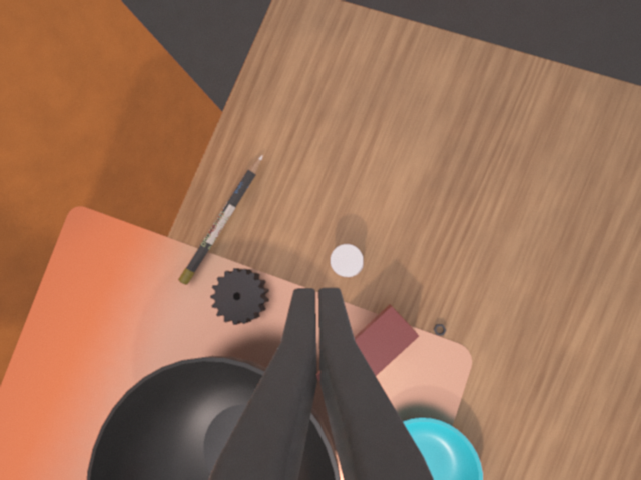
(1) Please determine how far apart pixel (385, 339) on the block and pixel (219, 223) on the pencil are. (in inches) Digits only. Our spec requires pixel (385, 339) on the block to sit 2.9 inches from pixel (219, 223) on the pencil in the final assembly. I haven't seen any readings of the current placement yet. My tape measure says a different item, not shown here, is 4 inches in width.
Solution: 7.5
